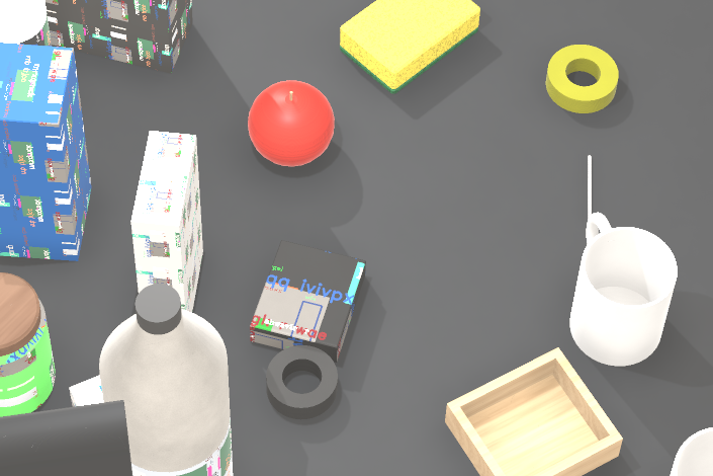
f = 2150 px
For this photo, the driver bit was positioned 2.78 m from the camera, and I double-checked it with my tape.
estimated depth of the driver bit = 2.78 m
